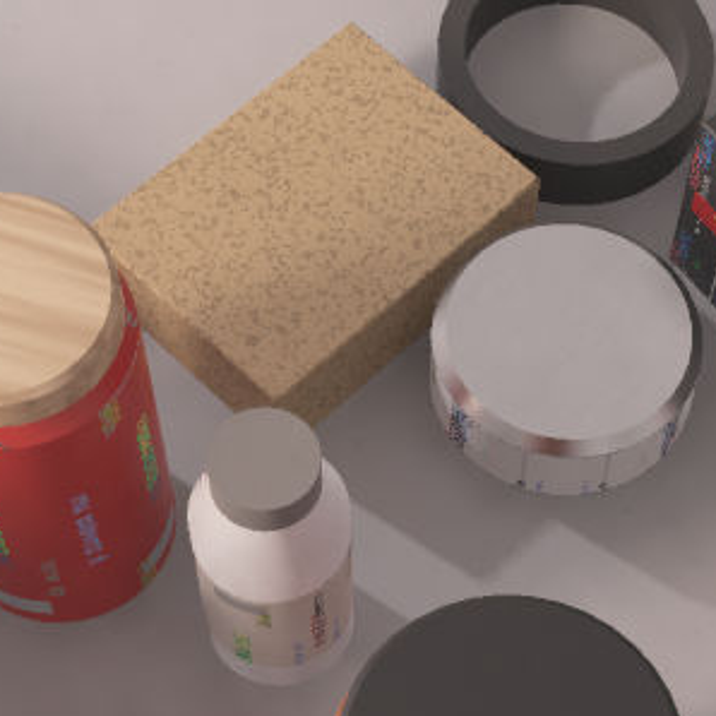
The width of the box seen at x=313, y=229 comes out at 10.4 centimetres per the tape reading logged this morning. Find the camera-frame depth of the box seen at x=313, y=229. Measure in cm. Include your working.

Real size: about 10.4 cm (your figure)
Edges: (170, 353), (454, 108)
Size in the image = sqrt((454 - 170)^2 + (353 - 108)^2) = 375 px
Focal length: about 2110 px
Distance from the camera = focal length * real size / size in the image = 2110 * 10.4 / 375 = 58.5 cm
